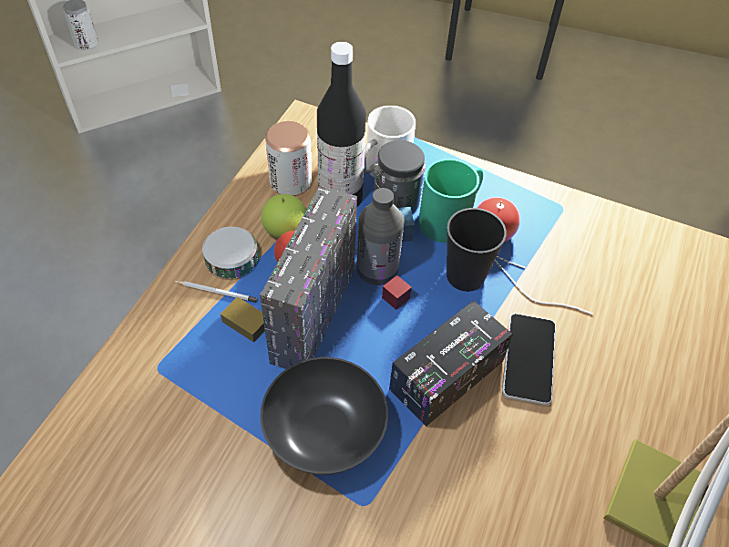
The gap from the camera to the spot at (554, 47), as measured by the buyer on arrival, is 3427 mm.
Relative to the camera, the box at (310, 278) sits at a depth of 1033 mm.
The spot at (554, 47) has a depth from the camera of 3427 mm.
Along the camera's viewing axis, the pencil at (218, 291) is 1241 mm out.
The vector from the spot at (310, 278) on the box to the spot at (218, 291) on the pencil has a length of 271 mm.
